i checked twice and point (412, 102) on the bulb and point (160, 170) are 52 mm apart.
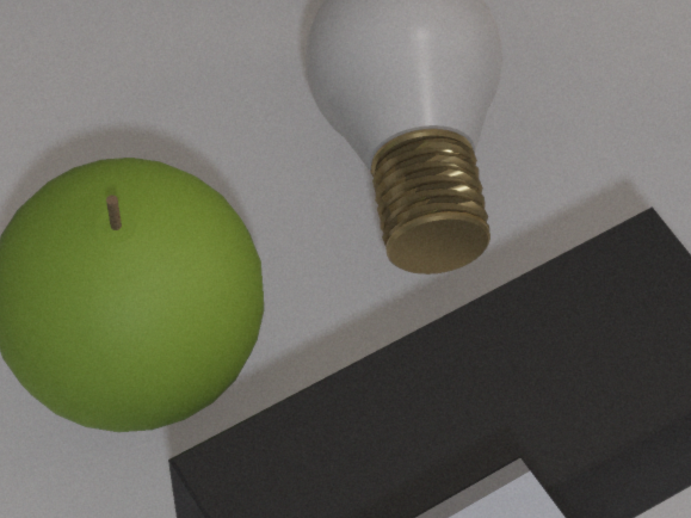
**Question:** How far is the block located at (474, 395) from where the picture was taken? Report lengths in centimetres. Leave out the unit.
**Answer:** 41.1

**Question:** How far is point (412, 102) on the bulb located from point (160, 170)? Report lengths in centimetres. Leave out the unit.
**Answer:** 5.2

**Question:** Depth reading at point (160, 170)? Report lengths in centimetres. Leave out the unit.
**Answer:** 42.7

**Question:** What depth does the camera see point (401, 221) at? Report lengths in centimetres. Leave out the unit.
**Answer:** 44.1

